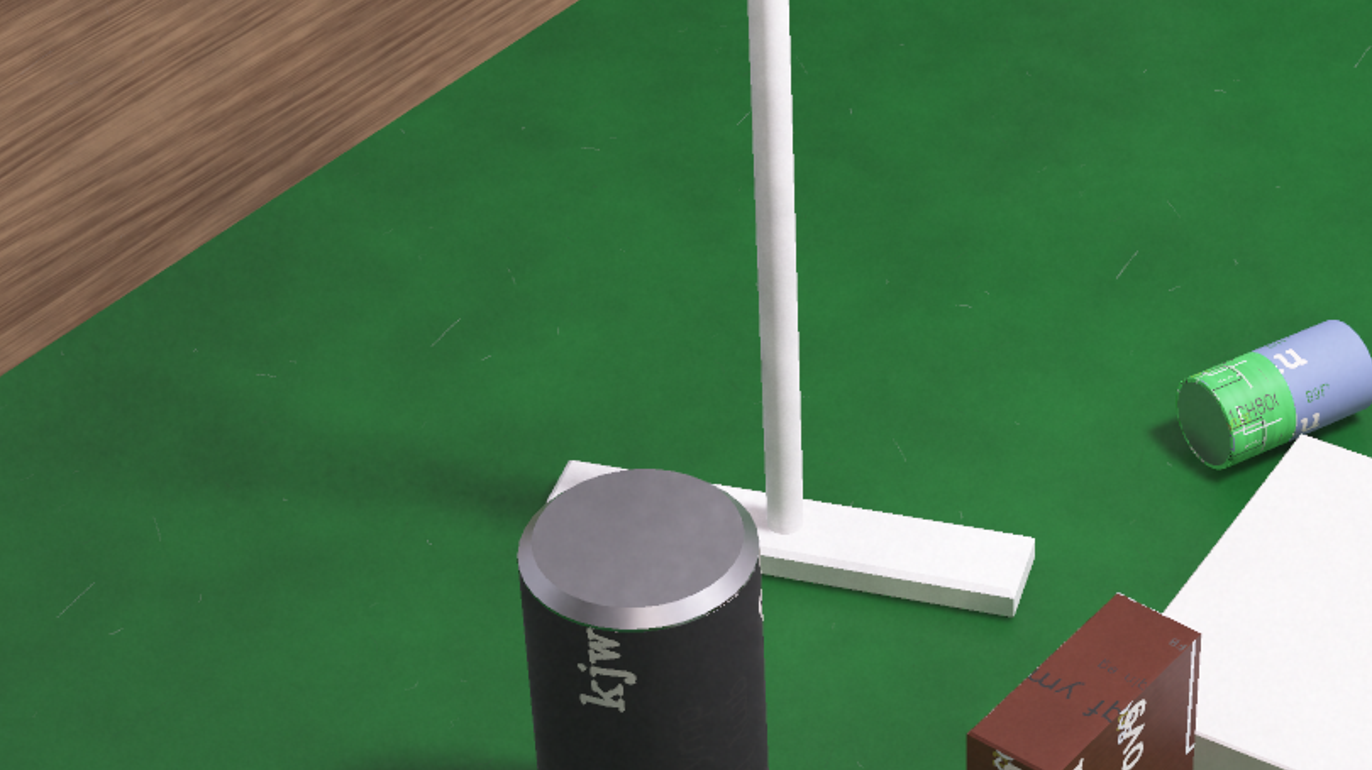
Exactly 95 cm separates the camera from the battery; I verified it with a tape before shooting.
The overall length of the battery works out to 6 cm.
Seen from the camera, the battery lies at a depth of 95 cm.
